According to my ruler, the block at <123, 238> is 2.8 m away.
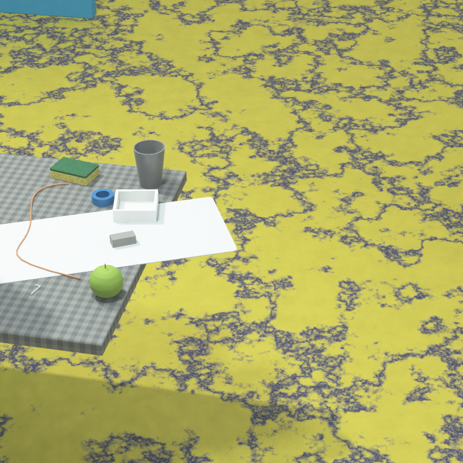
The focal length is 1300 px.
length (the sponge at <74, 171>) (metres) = 0.11
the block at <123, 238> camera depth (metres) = 2.8
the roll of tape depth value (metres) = 2.95
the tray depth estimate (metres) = 2.95
